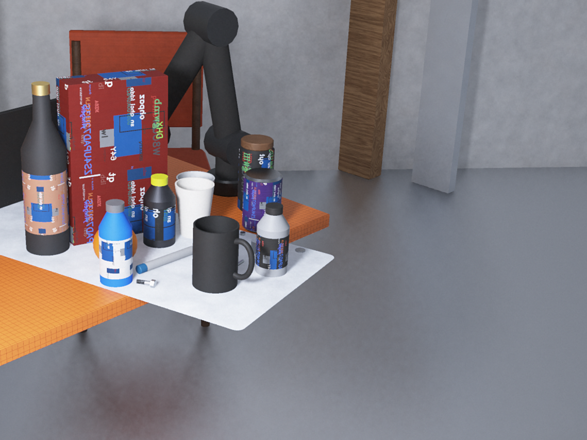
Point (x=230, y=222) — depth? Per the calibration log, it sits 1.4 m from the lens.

It's 1.4 m away.

